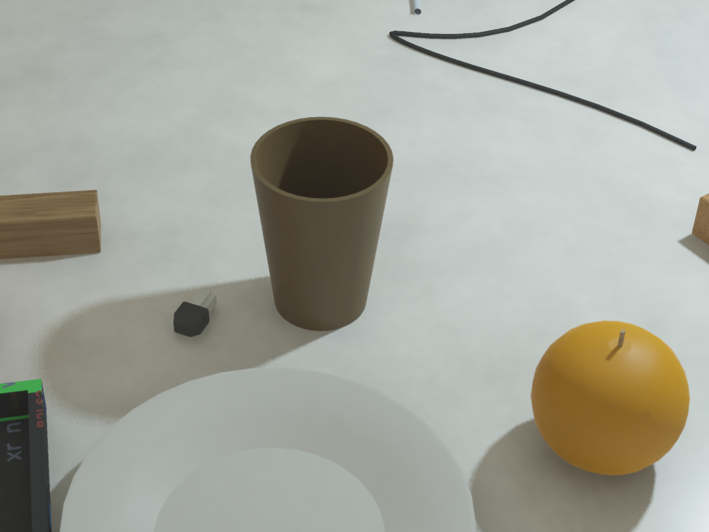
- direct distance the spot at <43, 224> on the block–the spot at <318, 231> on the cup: 0.195 m
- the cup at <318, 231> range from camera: 0.767 m
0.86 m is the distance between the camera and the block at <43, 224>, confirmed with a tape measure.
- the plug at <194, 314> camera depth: 0.823 m
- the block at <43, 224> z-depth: 0.86 m
